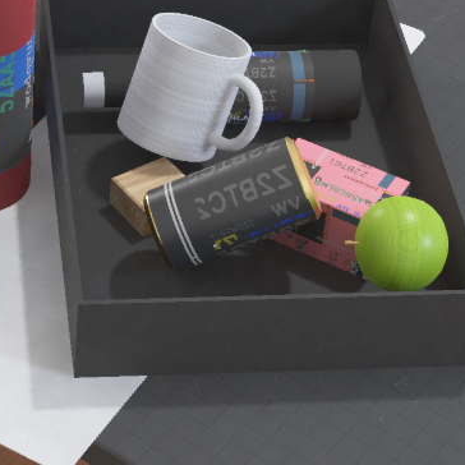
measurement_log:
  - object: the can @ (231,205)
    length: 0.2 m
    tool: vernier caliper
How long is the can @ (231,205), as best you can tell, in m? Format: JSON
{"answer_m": 0.2}
